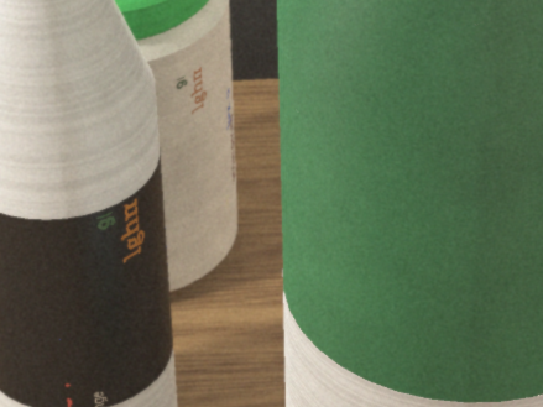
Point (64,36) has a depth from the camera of 55.8 cm.
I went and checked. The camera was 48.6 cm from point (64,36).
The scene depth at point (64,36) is 48.6 cm.
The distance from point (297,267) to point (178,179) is 19.9 cm.
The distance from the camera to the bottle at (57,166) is 49.6 cm.
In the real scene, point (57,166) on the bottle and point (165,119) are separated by 9.8 cm, point to point.
